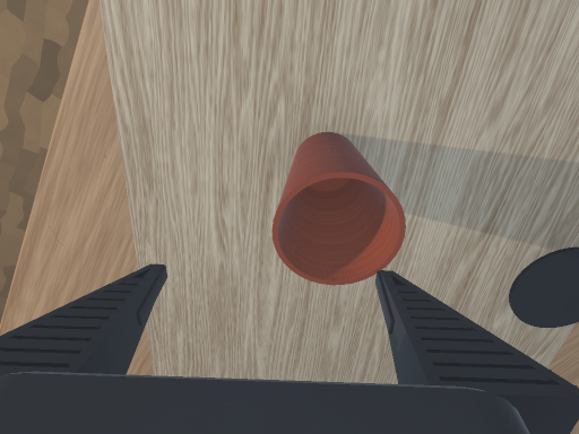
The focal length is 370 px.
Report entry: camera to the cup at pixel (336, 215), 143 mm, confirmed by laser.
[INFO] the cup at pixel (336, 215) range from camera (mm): 143
